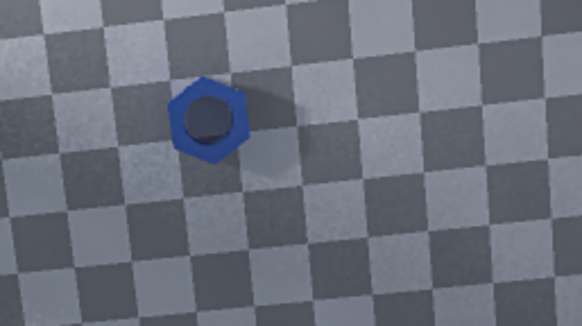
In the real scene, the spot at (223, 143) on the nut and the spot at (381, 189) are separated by 75 millimeters, point to point.
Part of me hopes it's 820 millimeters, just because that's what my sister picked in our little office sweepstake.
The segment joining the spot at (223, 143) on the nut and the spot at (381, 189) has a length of 75 millimeters.
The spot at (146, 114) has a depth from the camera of 360 millimeters.
